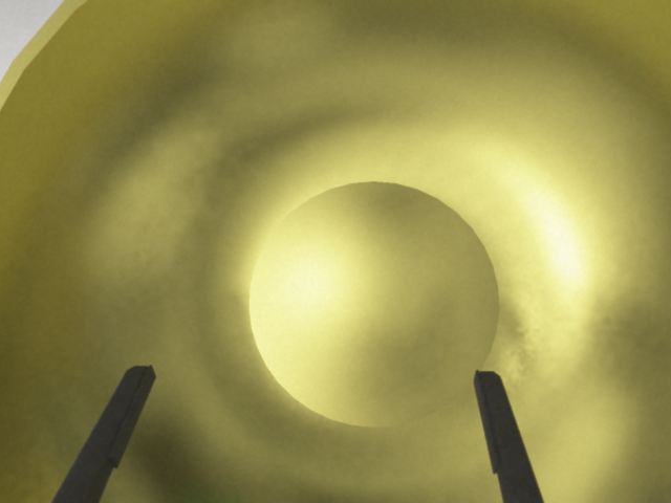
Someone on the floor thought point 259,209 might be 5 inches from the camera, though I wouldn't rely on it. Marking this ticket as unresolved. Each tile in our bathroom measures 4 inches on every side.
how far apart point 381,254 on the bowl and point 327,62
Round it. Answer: They're about 2 inches apart.
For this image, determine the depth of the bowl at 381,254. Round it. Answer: It's roughly 6 inches from the lens.
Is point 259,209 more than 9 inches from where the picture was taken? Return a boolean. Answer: False
